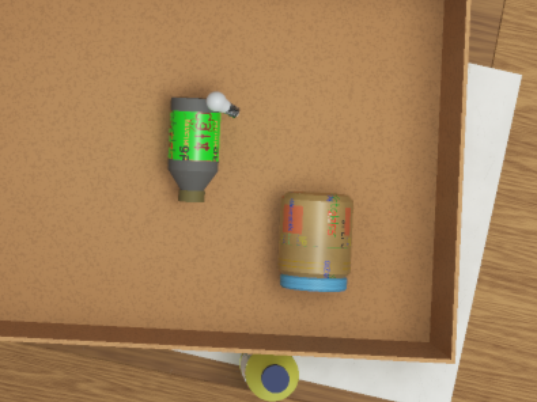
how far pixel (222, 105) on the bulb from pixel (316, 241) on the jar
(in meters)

0.18 meters

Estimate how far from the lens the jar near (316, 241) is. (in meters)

2.94 meters

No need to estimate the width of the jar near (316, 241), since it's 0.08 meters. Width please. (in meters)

0.08 meters

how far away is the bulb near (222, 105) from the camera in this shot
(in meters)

2.96 meters

